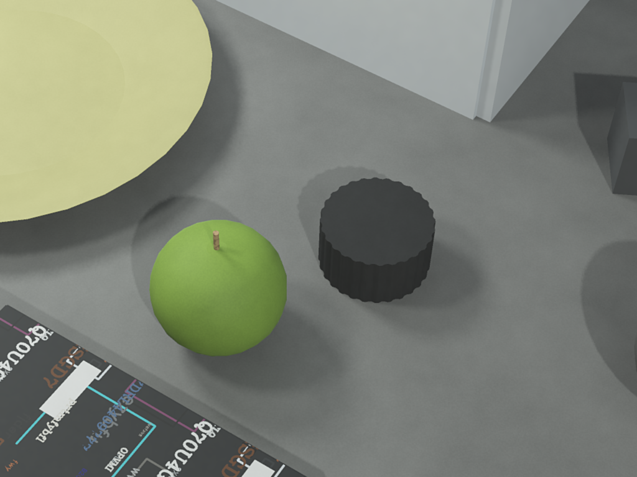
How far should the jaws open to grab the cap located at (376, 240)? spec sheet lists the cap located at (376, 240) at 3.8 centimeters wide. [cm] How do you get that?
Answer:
True size = 3.8 cm (as stated)
No estimate is needed, so the answer is 3.8 cm.
